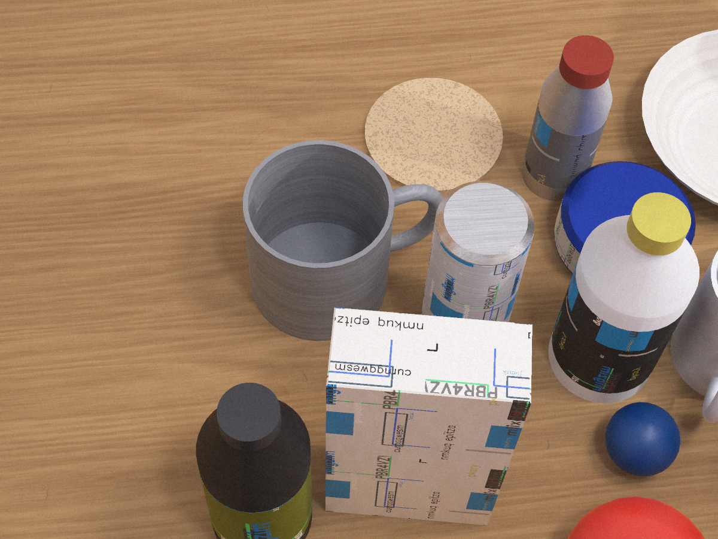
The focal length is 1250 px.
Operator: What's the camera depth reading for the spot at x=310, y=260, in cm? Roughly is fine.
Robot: 80 centimeters.
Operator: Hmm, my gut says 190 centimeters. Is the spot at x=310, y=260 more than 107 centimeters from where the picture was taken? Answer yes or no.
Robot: No.
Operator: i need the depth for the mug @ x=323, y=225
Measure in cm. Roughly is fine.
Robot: 81 centimeters.
